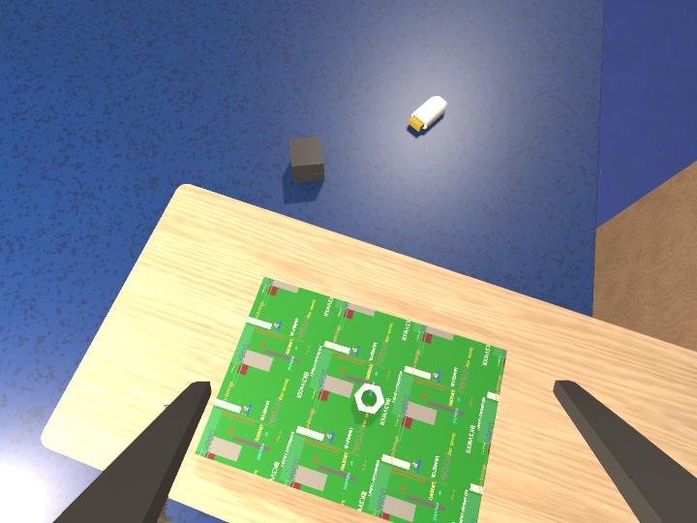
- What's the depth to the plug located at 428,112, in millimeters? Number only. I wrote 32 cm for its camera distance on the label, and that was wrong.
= 403
